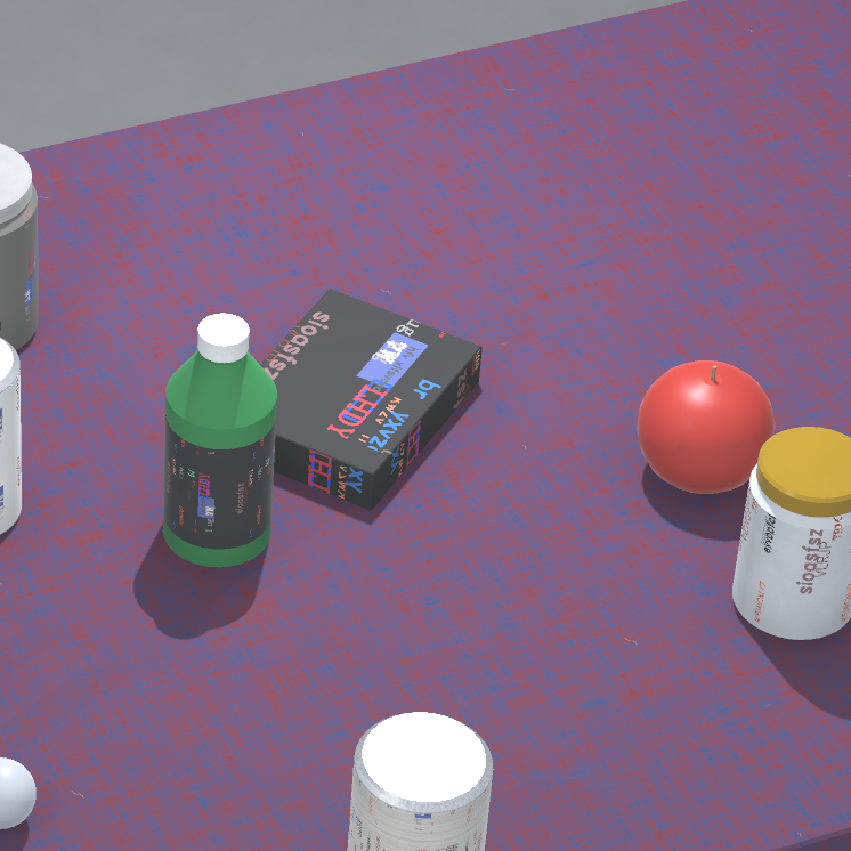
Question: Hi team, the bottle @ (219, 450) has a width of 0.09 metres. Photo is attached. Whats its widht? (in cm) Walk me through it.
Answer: True size ≈ 9.0 cm (your figure)
No estimate is needed, so the answer is 9.0 cm.
